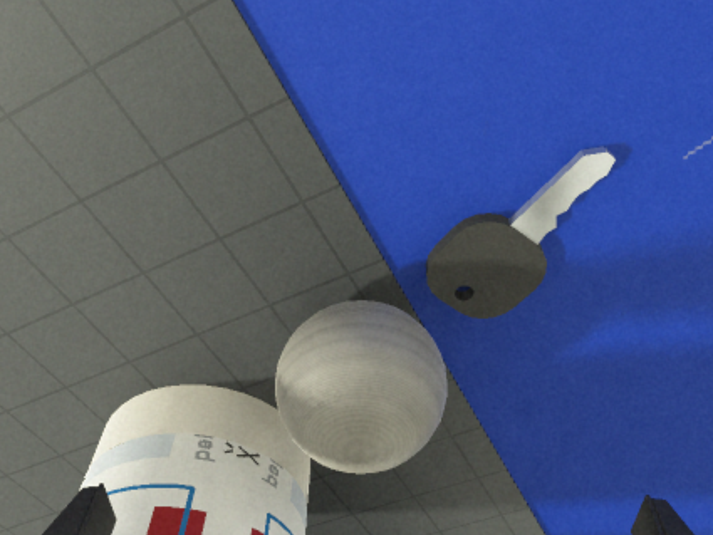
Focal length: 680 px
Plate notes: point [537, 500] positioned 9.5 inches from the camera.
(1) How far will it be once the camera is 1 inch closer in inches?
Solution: 8.5 inches
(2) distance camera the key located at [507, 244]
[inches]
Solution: 6.8 inches
